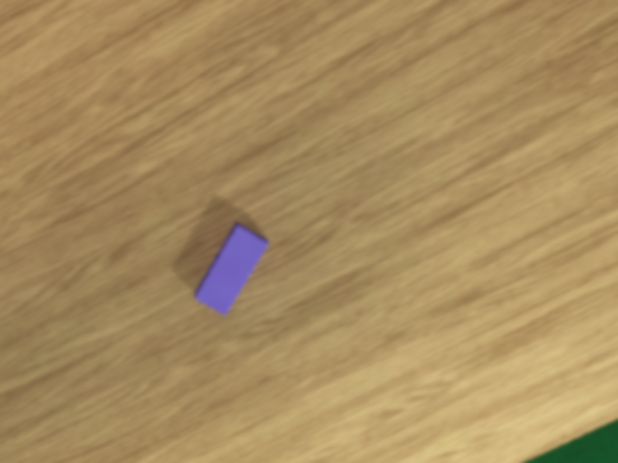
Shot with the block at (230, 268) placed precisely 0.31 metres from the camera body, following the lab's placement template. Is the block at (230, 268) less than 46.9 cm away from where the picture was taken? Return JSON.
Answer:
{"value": true}
